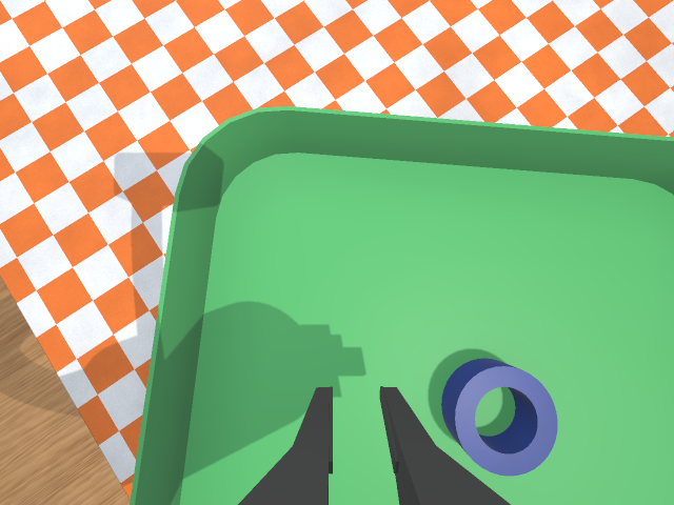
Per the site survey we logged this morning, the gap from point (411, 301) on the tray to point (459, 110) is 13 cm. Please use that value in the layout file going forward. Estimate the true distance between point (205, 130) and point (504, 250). Around 20.3 cm.
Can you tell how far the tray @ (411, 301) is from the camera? Around 18.3 cm.
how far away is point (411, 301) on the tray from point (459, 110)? 13 cm.
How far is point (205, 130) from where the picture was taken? Around 19.7 cm.
